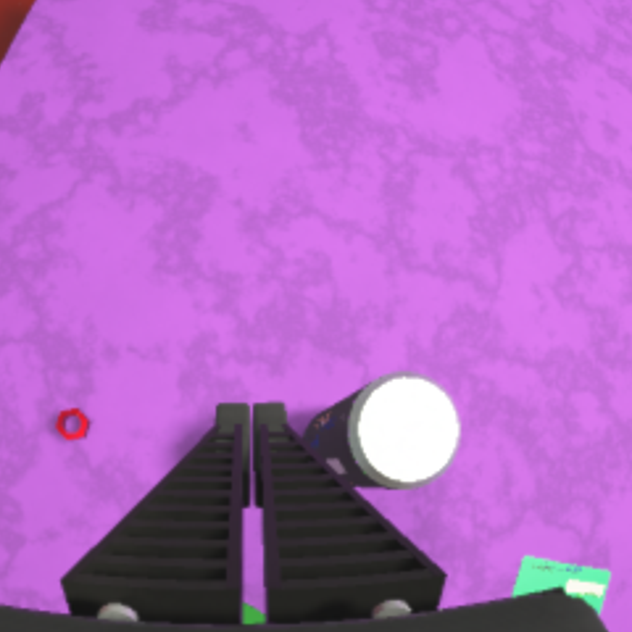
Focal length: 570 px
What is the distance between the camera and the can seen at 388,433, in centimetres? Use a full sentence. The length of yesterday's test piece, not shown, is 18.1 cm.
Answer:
The can seen at 388,433 has a depth from the camera of 24.3 cm.
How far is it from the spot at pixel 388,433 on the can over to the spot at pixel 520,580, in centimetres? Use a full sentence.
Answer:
From the spot at pixel 388,433 on the can to the spot at pixel 520,580 it is 22 cm.
